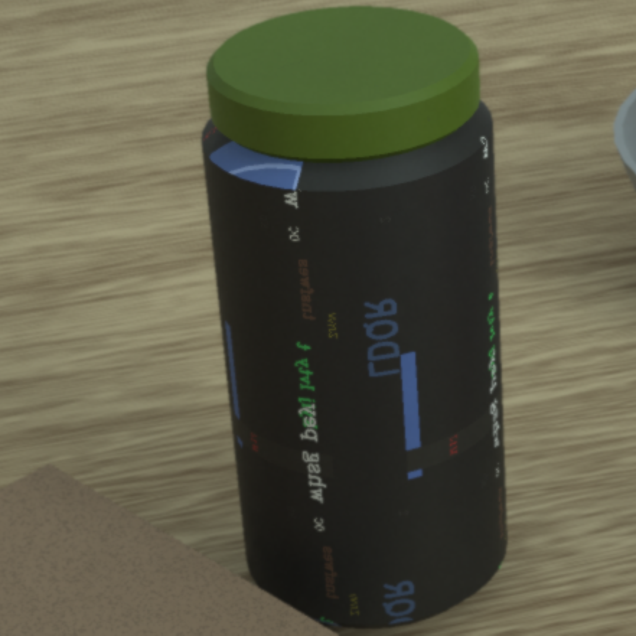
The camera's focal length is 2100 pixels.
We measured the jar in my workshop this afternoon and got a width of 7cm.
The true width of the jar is 7cm.
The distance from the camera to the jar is 51cm.
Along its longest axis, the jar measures 16cm.
